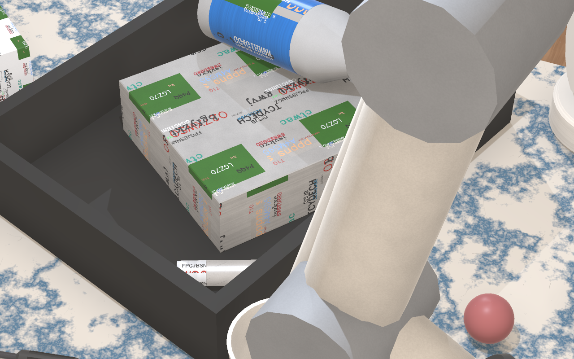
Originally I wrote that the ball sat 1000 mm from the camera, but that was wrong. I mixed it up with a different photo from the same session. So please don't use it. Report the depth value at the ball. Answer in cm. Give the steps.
Physical size ≈ 3.9 cm
Edge pixels: (463, 318), (514, 318)
Size in pixels = 514 − 463 = 51 px
Focal length ≈ 1320 px
Distance from the camera = focal length × physical size ÷ size in pixels = 1320 × 3.9 ÷ 51 = 100.9 cm
